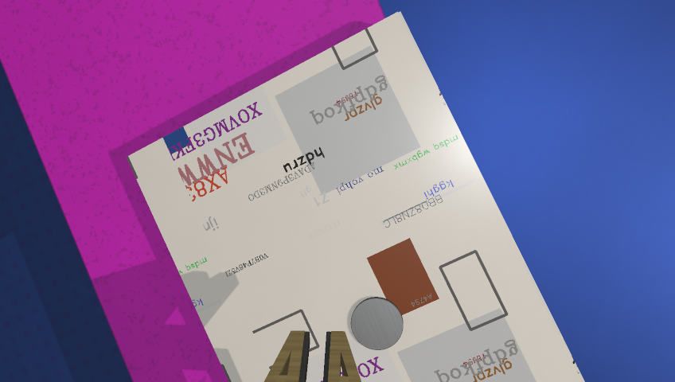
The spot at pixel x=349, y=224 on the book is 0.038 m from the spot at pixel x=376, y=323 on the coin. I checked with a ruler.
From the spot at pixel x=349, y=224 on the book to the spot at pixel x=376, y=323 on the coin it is 0.038 m.
